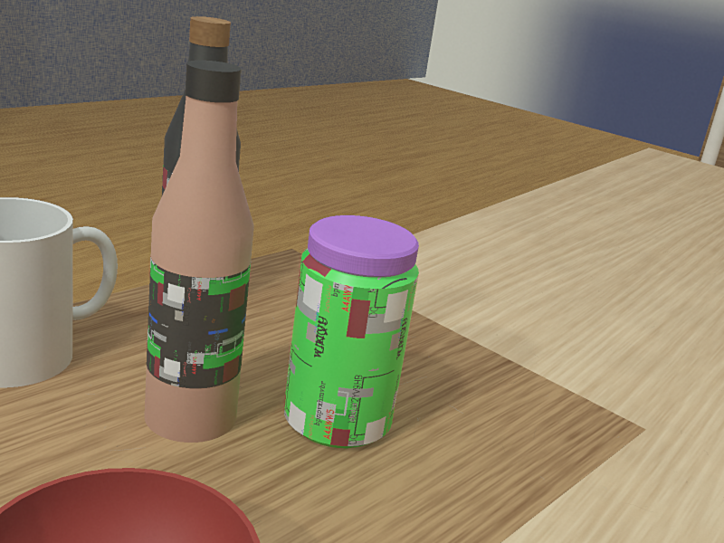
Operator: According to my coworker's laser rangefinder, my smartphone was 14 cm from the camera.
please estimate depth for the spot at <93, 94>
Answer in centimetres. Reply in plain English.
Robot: Roughly 388.1 cm from the viewpoint.
